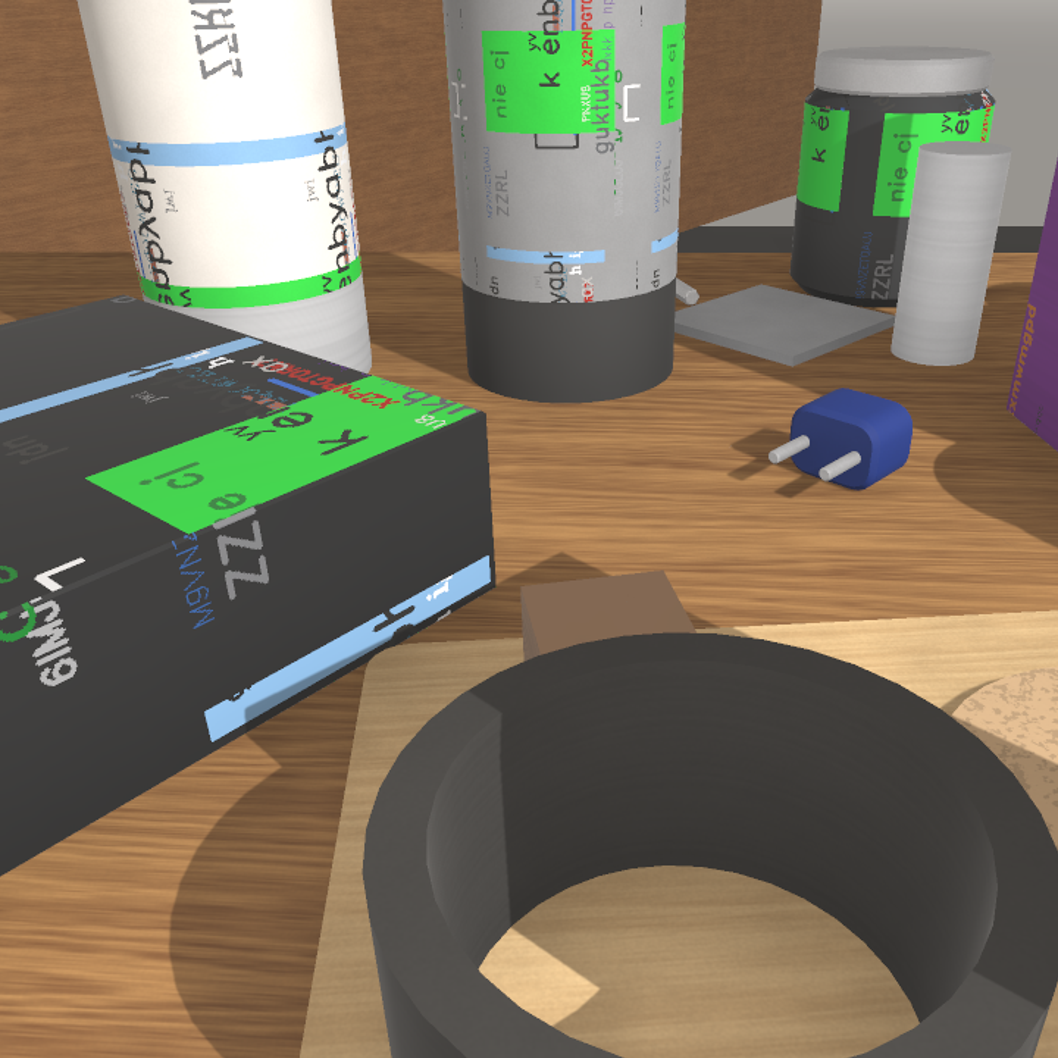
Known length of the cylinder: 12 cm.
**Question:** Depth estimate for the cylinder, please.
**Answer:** 57.8 cm

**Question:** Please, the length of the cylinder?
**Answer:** 12 cm

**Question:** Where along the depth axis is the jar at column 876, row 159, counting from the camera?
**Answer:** 65.9 cm

